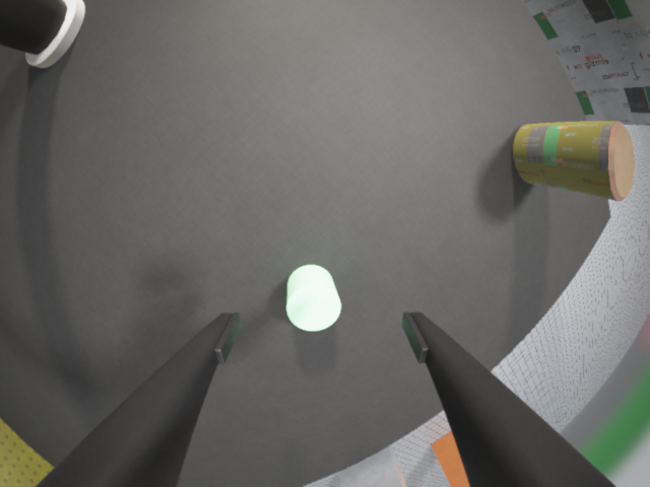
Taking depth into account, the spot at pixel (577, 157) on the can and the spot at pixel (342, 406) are 36 cm apart.
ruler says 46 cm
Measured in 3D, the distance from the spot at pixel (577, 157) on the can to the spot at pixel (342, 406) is 46 cm.
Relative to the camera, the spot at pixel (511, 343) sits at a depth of 39 cm.
